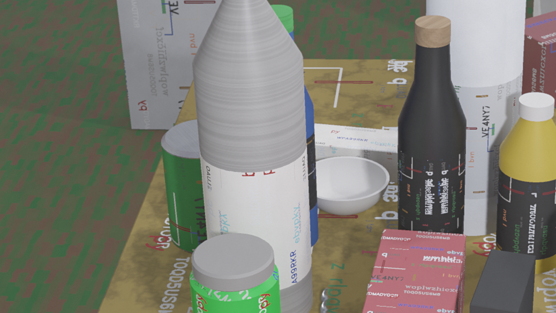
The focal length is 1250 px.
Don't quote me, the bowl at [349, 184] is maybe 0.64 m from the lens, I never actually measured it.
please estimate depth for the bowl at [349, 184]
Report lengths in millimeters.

1266 mm

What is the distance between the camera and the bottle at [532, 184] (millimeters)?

1079 mm

